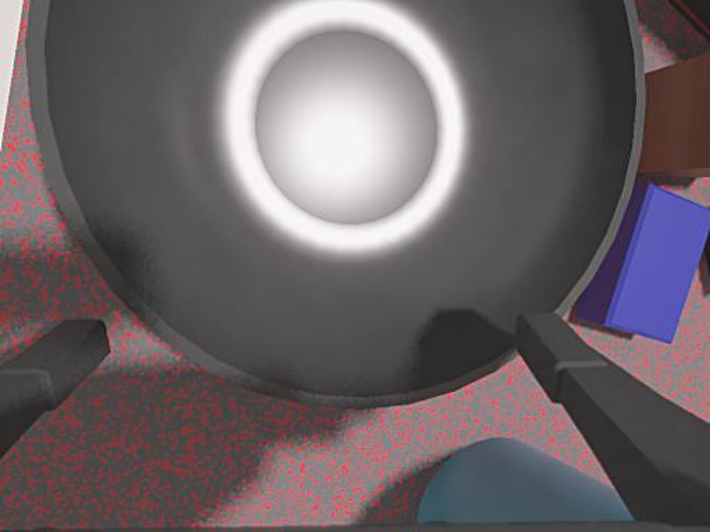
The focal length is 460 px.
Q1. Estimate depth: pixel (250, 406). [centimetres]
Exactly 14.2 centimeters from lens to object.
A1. 14.2 centimeters

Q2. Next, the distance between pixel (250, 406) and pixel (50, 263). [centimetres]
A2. About 6.8 centimeters

